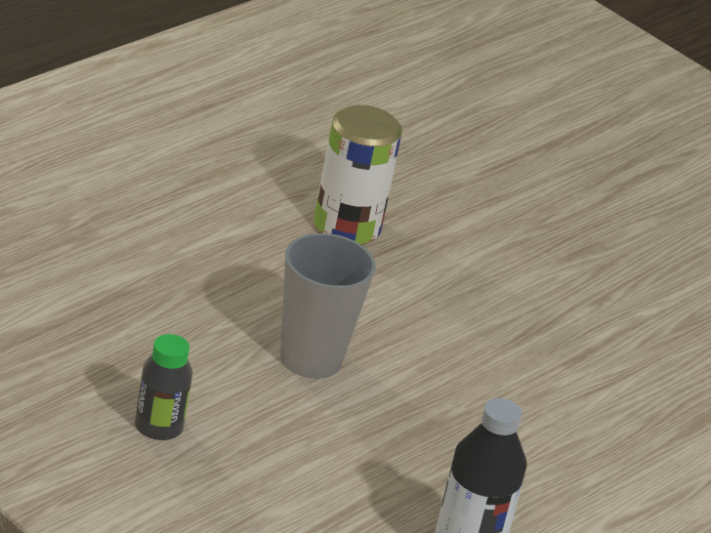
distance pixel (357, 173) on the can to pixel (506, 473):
0.46 m
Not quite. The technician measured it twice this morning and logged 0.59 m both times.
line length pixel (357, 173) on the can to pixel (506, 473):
0.59 m
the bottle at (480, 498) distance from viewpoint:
2.65 m
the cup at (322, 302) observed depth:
2.88 m
